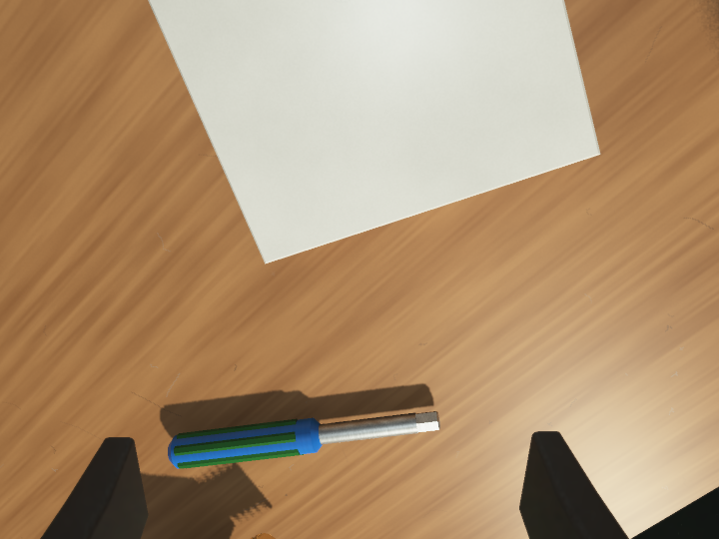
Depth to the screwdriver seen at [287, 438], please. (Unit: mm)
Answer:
287 mm
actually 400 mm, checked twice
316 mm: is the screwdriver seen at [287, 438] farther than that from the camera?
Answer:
yes
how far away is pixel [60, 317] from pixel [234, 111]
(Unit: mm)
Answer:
194 mm
